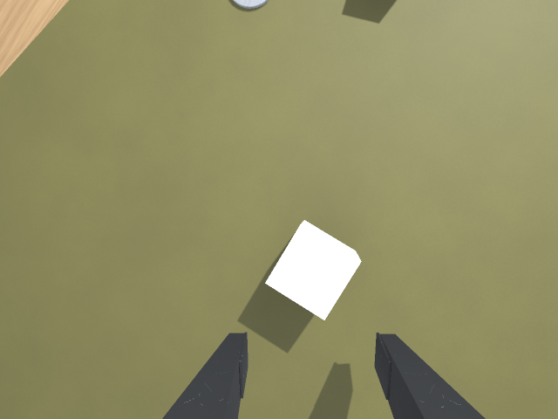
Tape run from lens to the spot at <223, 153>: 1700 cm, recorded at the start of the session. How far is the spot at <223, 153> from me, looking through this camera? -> It looks closer to 18.5 cm, so I'd double-check that 1700 cm.
